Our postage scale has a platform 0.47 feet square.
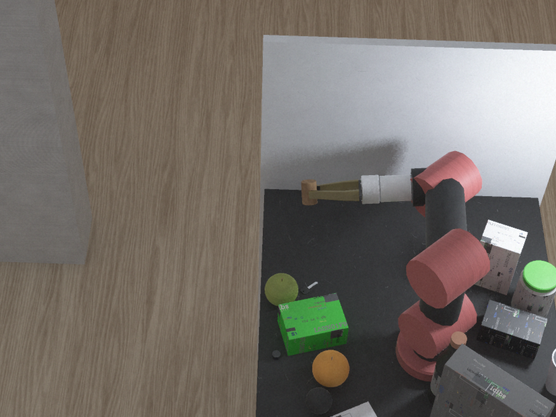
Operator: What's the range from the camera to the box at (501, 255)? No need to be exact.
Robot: Around 8 feet.
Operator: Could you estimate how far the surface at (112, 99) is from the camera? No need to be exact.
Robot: Approximately 13 feet.
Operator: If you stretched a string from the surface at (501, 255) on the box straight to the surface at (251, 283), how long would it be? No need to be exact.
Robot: I'd say 4 feet.
